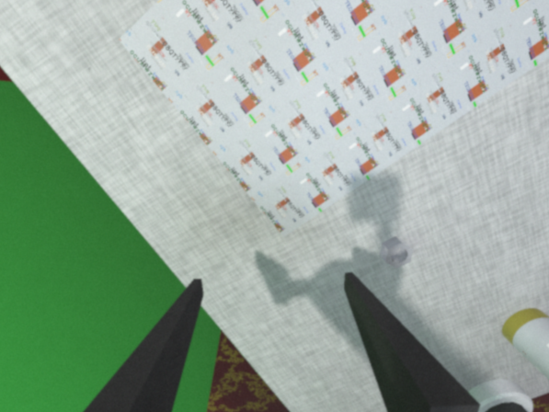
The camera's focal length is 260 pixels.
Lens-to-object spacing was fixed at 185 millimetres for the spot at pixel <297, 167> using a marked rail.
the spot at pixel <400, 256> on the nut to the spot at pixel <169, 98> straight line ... 210 millimetres
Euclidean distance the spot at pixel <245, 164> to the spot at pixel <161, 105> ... 66 millimetres
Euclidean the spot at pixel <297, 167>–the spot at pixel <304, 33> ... 83 millimetres
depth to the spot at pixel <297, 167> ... 185 millimetres
